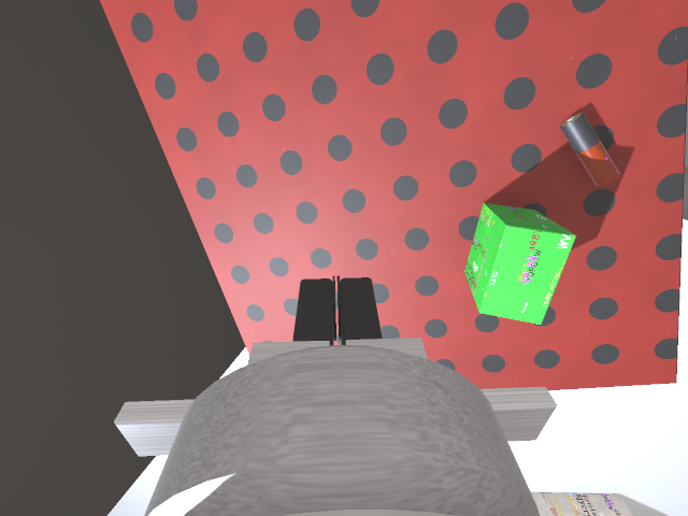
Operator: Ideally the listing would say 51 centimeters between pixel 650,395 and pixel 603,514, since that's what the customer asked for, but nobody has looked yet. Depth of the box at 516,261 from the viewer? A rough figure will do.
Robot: 25 centimeters
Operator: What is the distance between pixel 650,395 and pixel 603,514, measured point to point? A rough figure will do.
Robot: 50 centimeters
